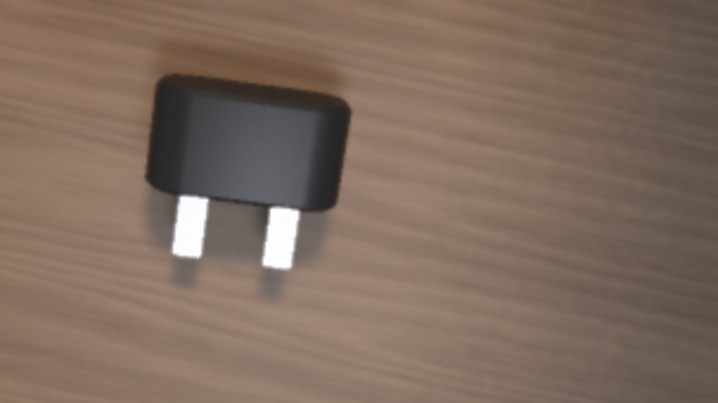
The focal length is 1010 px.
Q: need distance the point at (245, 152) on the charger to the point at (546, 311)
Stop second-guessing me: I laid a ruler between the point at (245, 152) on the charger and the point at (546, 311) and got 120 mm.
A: 120 mm
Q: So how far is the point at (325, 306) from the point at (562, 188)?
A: 85 mm
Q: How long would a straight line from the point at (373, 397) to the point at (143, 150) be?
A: 113 mm
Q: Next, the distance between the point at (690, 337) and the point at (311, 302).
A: 127 mm
